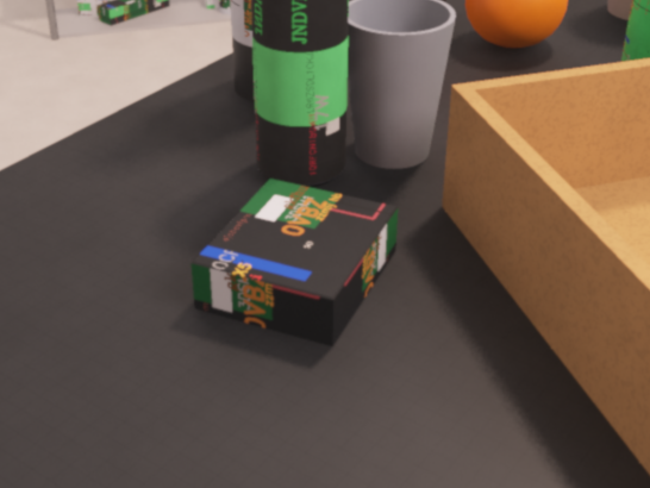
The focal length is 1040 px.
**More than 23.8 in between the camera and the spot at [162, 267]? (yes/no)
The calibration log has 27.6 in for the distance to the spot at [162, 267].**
Yes.

